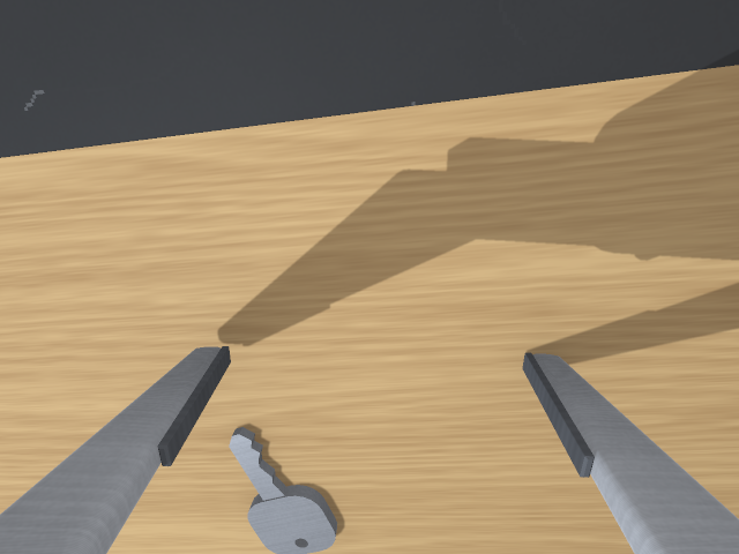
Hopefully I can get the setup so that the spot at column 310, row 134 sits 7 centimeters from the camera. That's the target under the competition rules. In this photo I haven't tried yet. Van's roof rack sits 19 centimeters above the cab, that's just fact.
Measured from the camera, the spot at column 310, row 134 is 8.6 centimeters away.
